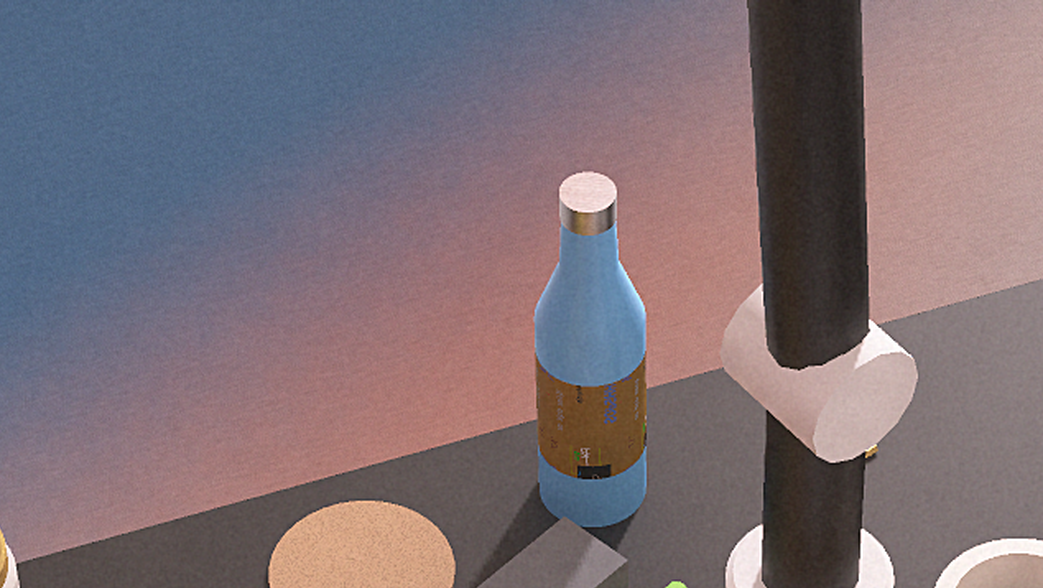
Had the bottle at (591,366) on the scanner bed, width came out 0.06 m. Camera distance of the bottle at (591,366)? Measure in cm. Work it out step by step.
True span = 6.0 cm (given)
Opposite edges: (535, 349), (645, 349)
Apparent span = 645 - 535 = 110 px
Focal length ≈ 4270 px
Distance from the camera = focal length · true span / apparent span = 4270 · 6.0 / 110 = 232.9 cm
